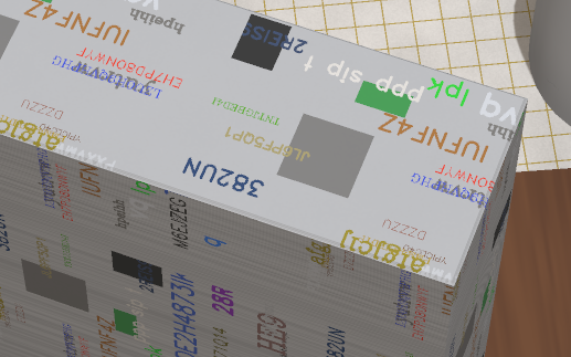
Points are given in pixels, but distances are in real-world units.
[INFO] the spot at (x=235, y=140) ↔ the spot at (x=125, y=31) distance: 4 cm
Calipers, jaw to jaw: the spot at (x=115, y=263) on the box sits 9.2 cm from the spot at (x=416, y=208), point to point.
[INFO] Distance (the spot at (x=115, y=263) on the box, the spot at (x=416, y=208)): 9.2 cm
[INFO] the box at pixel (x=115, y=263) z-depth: 69.4 cm
